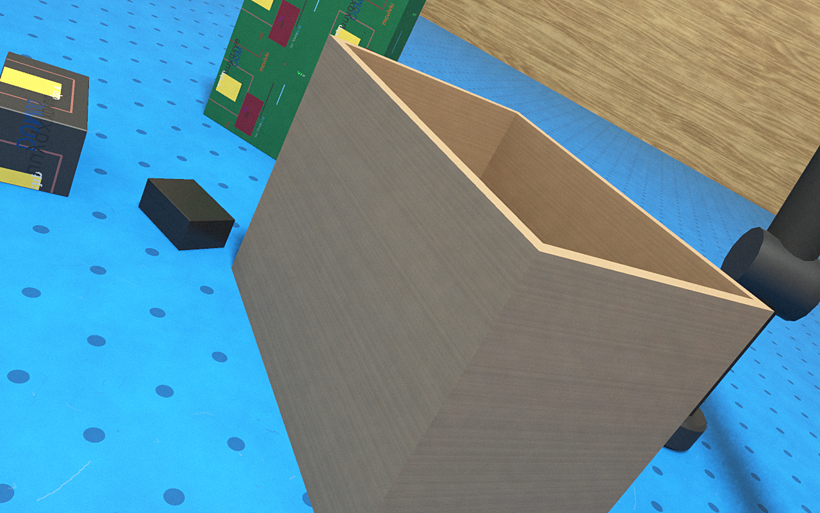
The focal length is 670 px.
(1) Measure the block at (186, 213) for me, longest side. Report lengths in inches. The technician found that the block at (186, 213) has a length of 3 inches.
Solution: 3 inches
